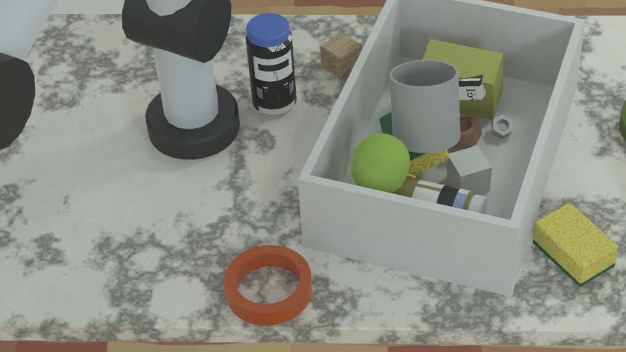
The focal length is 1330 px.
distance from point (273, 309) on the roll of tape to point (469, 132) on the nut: 36 centimeters
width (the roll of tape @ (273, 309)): 10 centimeters
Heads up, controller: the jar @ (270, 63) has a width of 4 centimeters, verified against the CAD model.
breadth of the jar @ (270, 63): 4 centimeters
